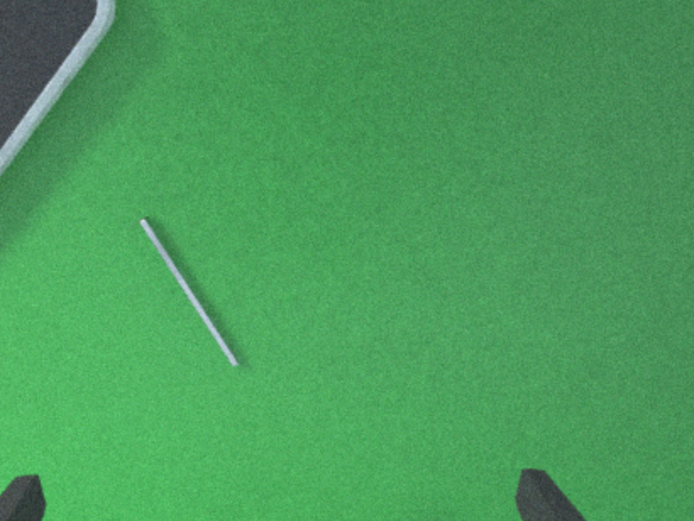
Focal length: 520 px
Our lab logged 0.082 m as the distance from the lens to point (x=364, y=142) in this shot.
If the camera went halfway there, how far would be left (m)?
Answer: 0.041 m
